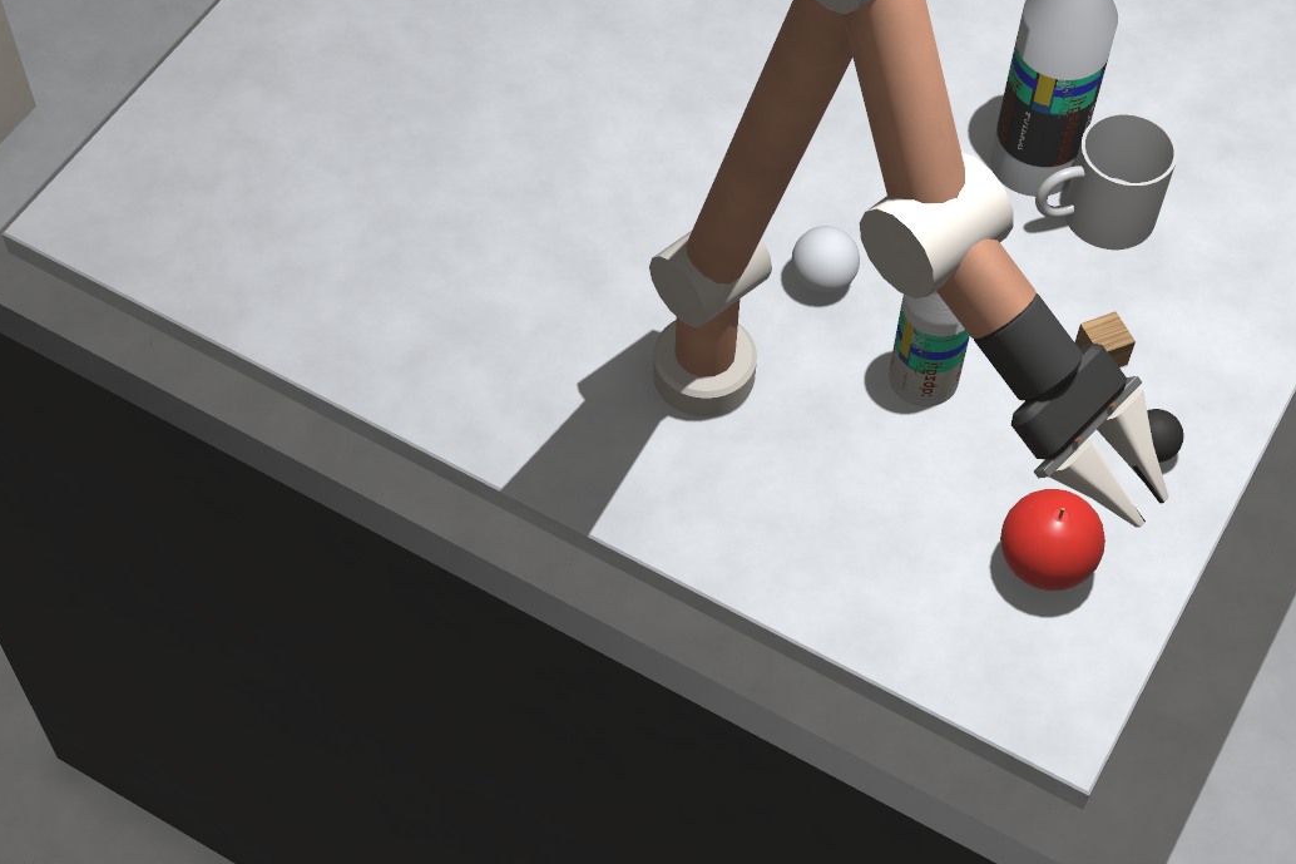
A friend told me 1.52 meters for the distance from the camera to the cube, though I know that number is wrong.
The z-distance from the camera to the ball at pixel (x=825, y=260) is 1.82 meters.
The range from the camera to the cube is 1.8 meters.
